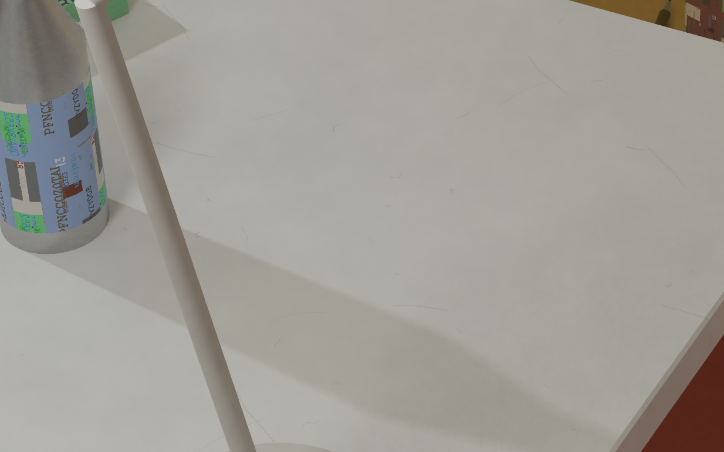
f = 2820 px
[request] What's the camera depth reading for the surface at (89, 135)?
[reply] 1.54 meters
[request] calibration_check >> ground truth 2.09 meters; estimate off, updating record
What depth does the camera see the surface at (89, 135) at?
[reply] 2.09 meters
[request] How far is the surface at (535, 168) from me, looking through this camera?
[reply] 2.18 meters
